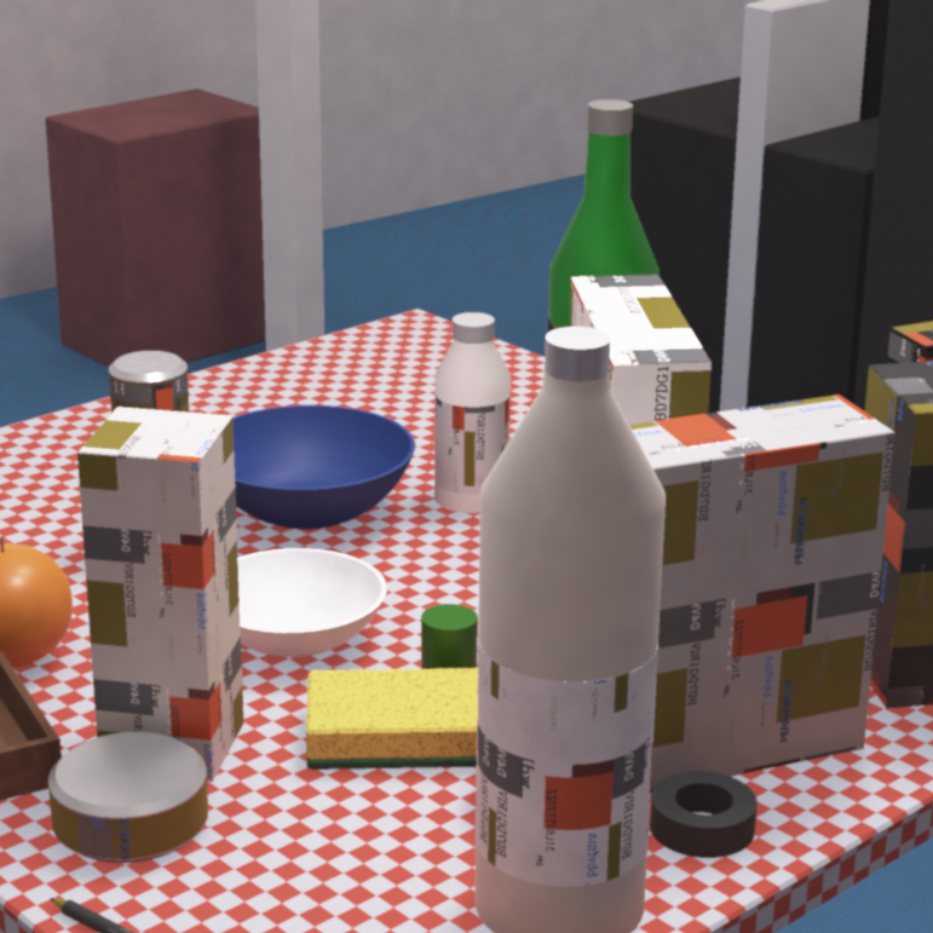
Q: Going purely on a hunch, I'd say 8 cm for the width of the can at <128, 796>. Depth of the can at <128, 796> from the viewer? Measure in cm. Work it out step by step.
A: Real size ≈ 8.3 cm
Edge pixels: (50, 797), (207, 797)
Apparent size = 207 − 50 = 157 px
Focal length ≈ 2120 px
Depth = focal length × real size / apparent size = 2120 × 8.3 / 157 = 112.1 cm
